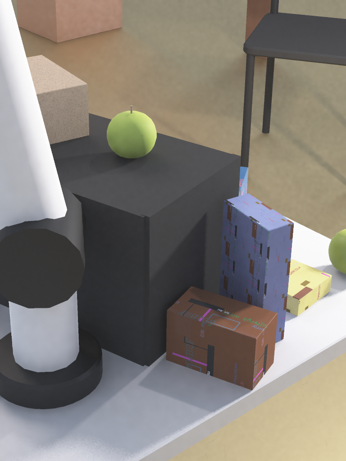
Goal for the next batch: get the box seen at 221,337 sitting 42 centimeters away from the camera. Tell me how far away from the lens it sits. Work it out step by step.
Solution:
Actual span ≈ 9.7 cm
Edges: (208, 374), (231, 299)
Span in pixels = √((231 − 208)² + (374 − 299)²) = 78 px
Focal length ≈ 940 px
Depth = focal length × actual span / span in pixels = 940 × 9.7 / 78 = 116.9 cm
